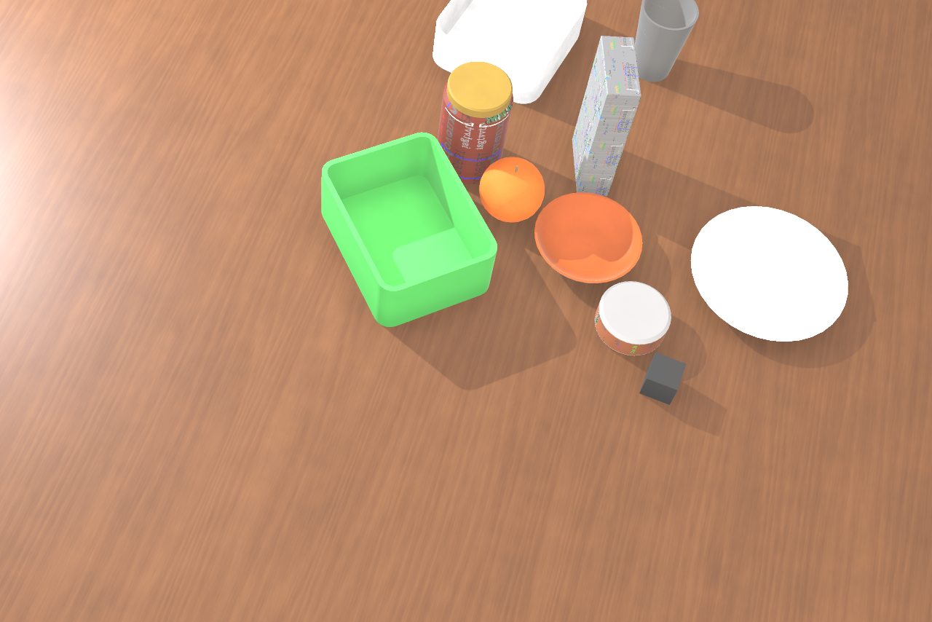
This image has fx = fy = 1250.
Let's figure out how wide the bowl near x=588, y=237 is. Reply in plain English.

Something like 0.13 meters.

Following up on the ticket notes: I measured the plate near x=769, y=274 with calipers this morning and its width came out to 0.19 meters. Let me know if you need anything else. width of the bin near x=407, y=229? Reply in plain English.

0.16 meters wide.

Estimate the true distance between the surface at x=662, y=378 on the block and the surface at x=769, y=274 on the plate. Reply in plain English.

Straight line: 0.23 meters.

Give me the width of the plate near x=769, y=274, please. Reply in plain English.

You said it's 0.19 meters.

